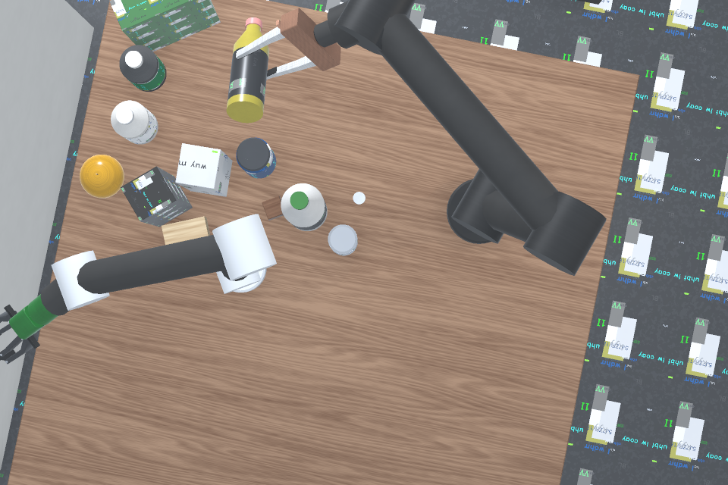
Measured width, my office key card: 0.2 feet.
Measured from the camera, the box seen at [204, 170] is 6.8 feet away.
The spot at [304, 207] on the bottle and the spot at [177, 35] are 1.6 feet apart.
